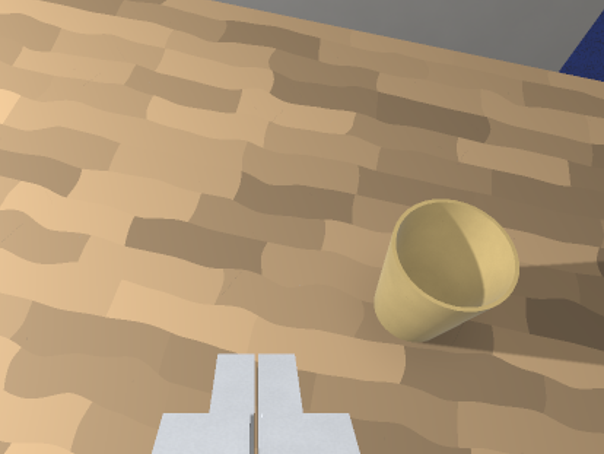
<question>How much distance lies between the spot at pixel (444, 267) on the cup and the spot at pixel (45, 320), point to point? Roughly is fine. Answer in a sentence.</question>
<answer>The vector from the spot at pixel (444, 267) on the cup to the spot at pixel (45, 320) has a length of 33 centimetres.</answer>
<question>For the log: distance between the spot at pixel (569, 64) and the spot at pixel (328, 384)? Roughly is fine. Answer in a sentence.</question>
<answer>The straight-line distance between the spot at pixel (569, 64) and the spot at pixel (328, 384) is 160 centimetres.</answer>
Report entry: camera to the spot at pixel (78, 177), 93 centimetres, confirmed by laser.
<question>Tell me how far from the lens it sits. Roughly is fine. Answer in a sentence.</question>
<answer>The scene depth at the spot at pixel (78, 177) is 93 centimetres.</answer>
